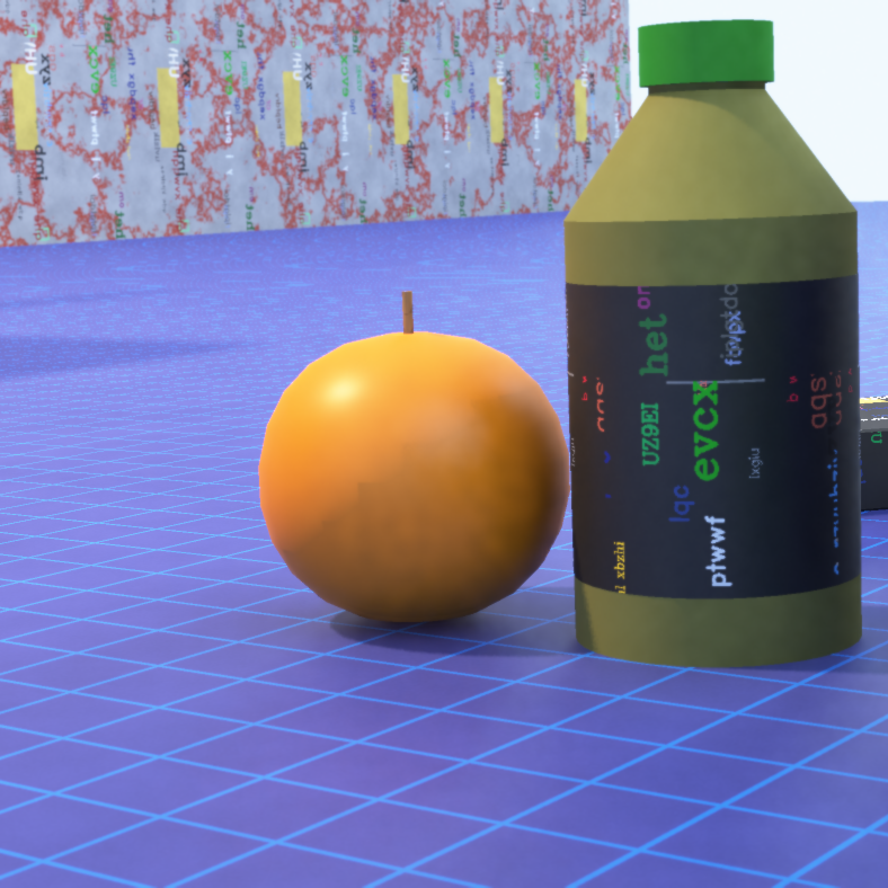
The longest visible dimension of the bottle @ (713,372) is 5.5 inches.
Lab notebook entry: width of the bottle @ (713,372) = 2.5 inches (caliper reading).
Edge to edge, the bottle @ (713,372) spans 2.5 inches.
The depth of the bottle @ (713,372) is 17 inches.
